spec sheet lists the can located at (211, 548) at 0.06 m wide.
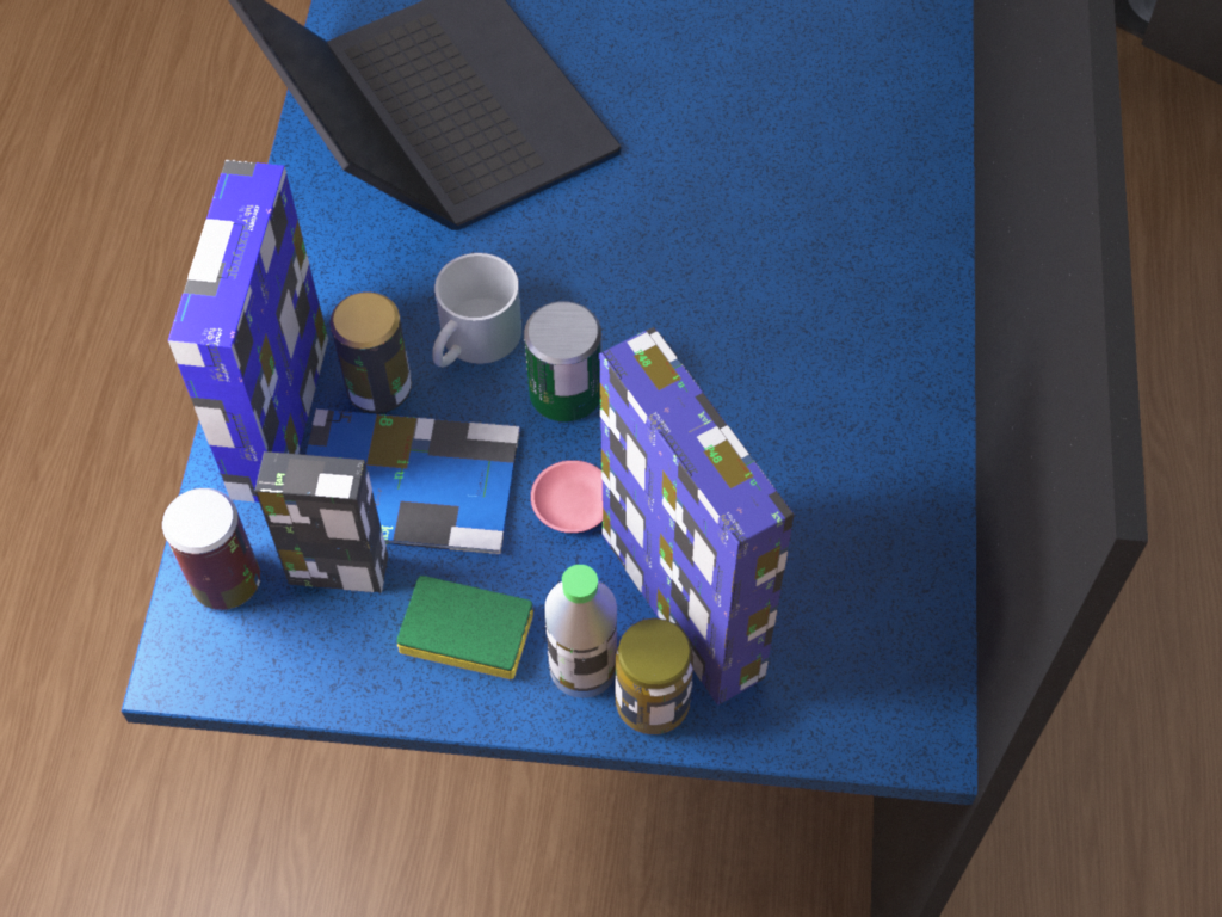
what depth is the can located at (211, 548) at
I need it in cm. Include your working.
Physical size ≈ 6.0 cm, as given
Opposite edges: (179, 565), (246, 533)
Size in pixels = √((246 − 179)² + (565 − 533)²) = 74 px
Focal length ≈ 1720 px
Depth = focal length × physical size ÷ size in pixels = 1720 × 6.0 ÷ 74 = 139.5 cm
